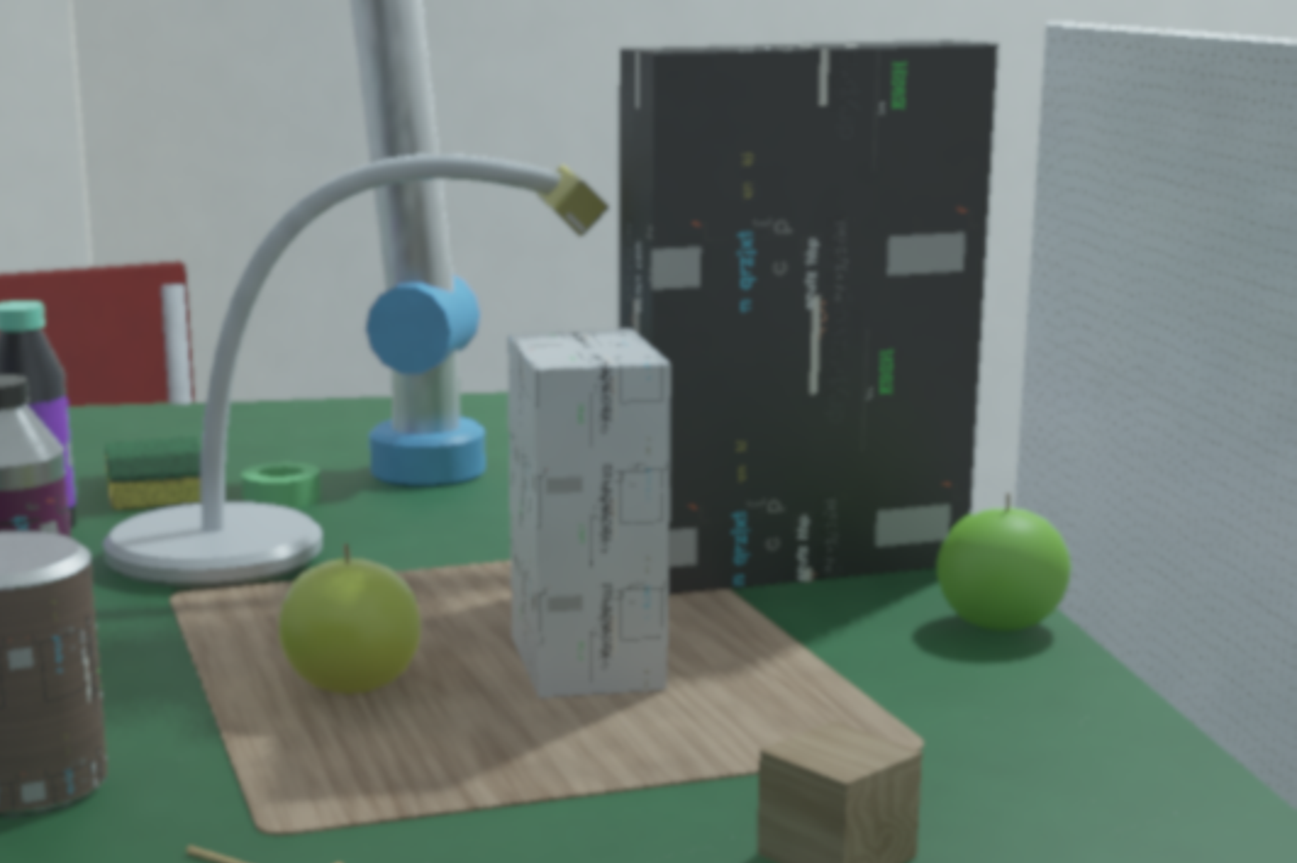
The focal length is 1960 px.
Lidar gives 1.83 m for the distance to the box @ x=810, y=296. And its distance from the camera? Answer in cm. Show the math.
Distance from the camera = 183.0 cm (given)
No estimate is needed, so the answer is 183.0 cm.
